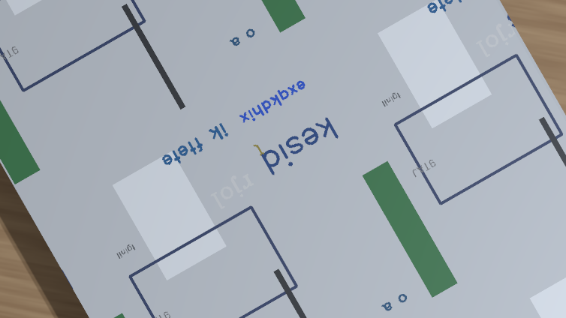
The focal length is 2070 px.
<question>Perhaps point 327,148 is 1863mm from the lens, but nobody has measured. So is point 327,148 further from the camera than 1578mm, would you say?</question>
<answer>no</answer>
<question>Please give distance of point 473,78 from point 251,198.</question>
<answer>74mm</answer>
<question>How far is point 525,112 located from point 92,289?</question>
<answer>137mm</answer>
